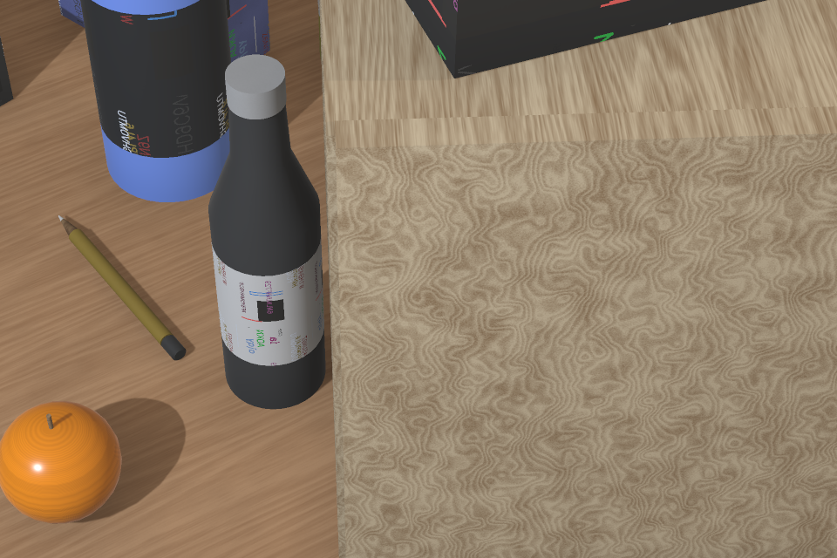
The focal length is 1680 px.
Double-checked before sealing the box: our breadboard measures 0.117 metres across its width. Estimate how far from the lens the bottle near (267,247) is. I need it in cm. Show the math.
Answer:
Real size ≈ 5.8 cm
Endpoints: (211, 234), (320, 229)
Size in the image = √((320 − 211)² + (234 − 229)²) = 109 px
Depth = focal length × real size ÷ size in the image = 1680 × 5.8 ÷ 109 = 89.4 cm
